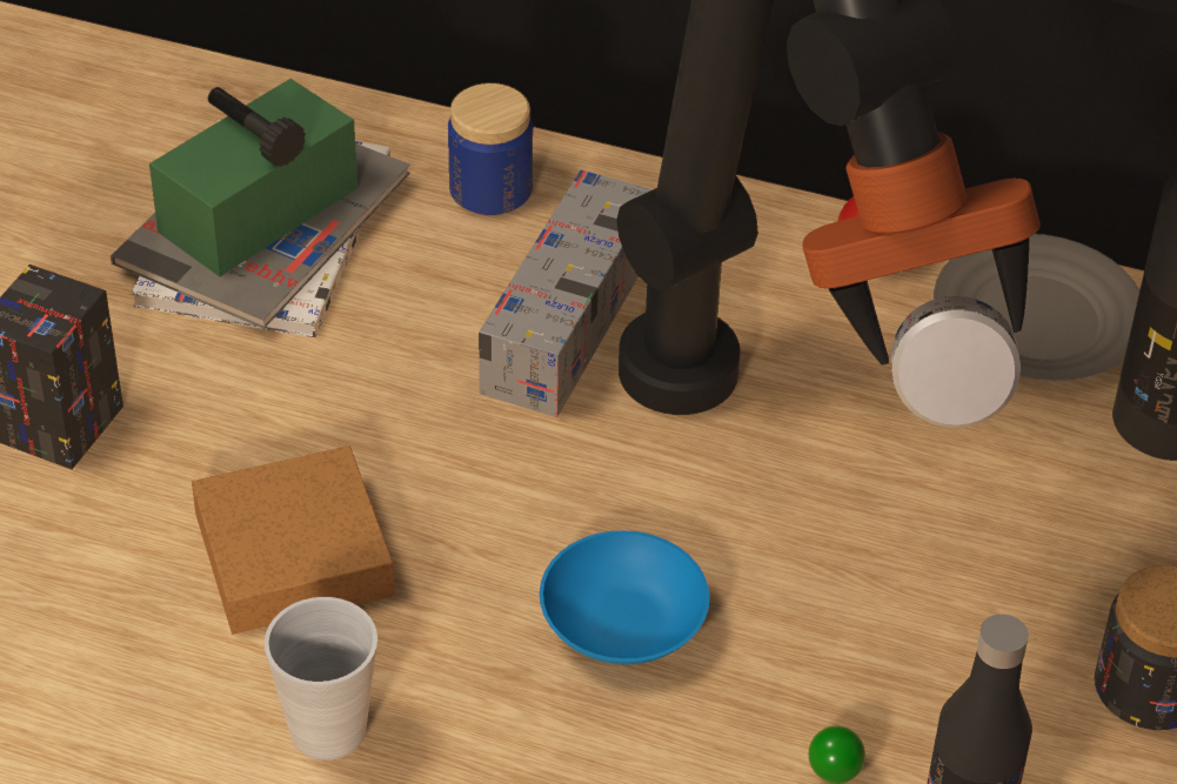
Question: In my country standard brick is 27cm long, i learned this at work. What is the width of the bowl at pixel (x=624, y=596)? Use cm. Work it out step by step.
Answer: Depth ≈ 192.0 cm
Edge pixels: (541, 605), (708, 589)
Span in pixels = √((708 − 541)² + (605 − 589)²) = 168 px
Focal length ≈ 2630 px
Real span = depth × span in pixels ÷ focal length = 192.0 × 168 ÷ 2630 = 12.3 cm
